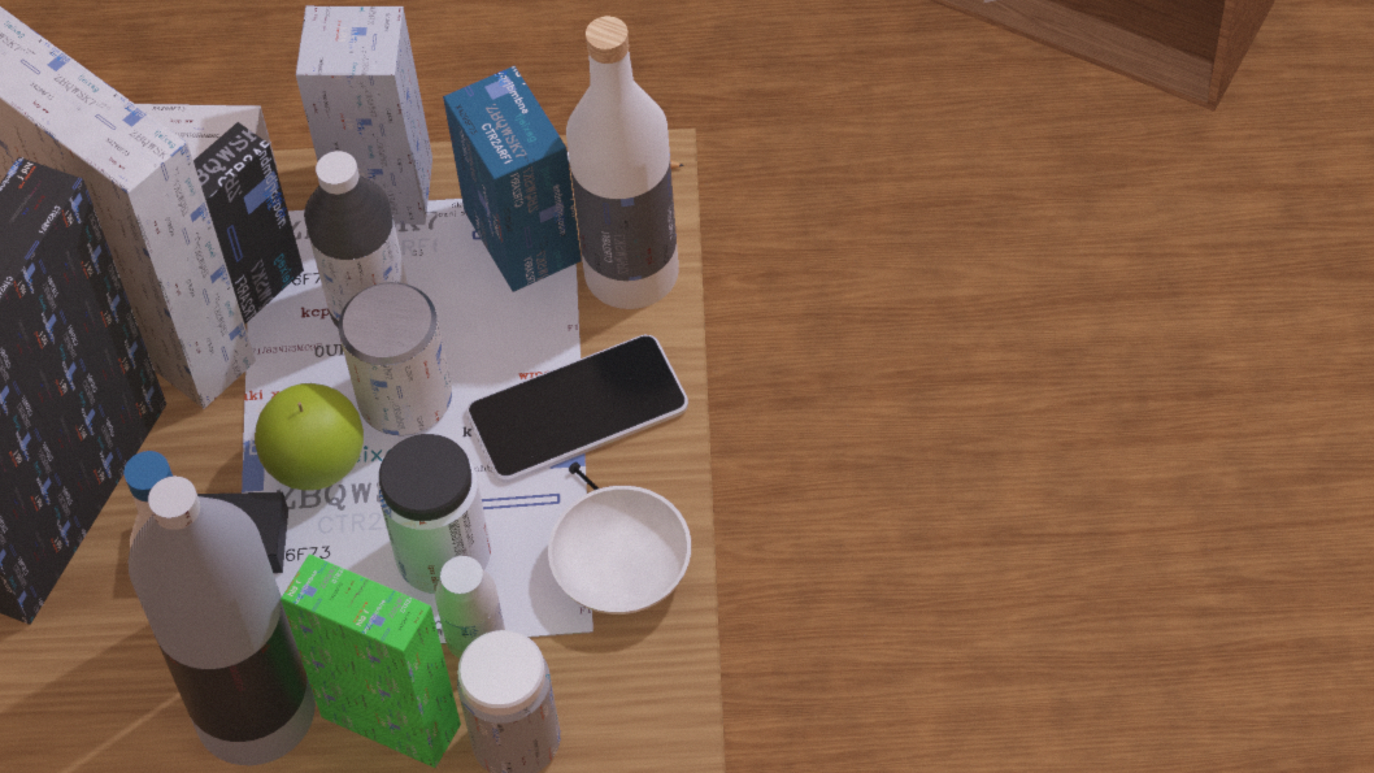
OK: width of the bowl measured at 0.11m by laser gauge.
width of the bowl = 0.11m.
